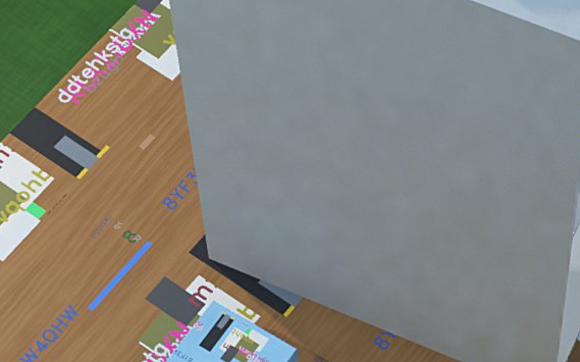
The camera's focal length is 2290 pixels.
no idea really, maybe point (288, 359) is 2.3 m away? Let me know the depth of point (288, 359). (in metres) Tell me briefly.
1.87 m.
